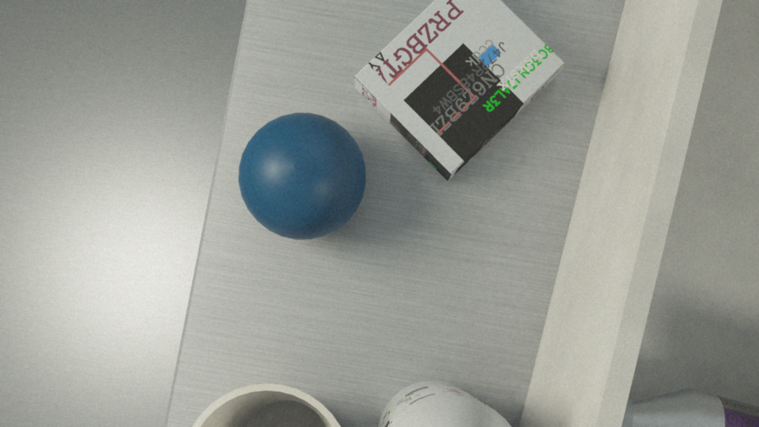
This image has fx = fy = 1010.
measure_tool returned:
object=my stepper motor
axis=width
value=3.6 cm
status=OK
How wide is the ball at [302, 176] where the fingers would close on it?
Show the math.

Distance from the camera ≈ 51.4 cm
Edges: (238, 176), (365, 176)
Size in the image = 365 - 238 = 127 px
Physical size = distance from the camera · size in the image / focal length = 51.4 · 127 / 1010 = 6.5 cm
